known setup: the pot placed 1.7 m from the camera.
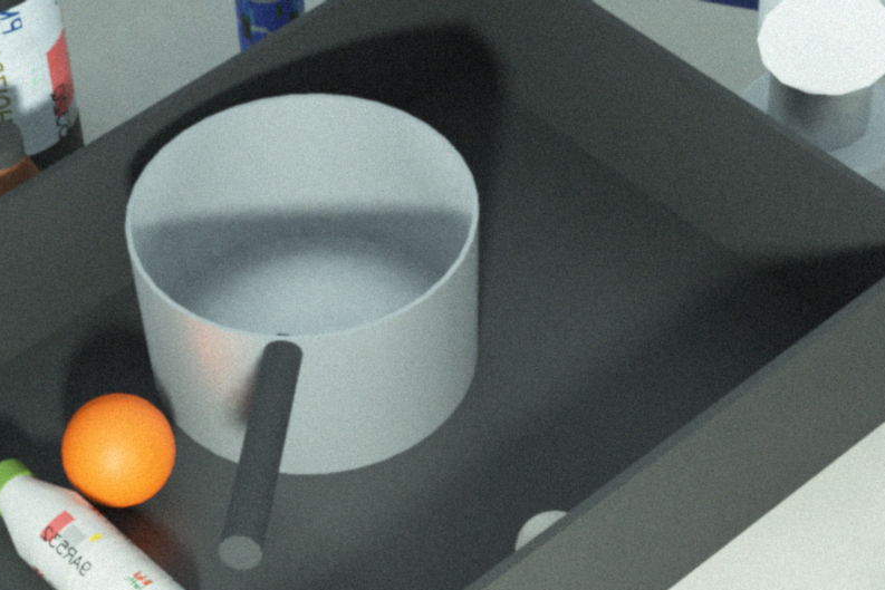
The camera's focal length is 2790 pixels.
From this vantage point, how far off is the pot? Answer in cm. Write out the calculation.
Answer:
Depth = 170.0 cm (given)
Answer: 170.0 cm
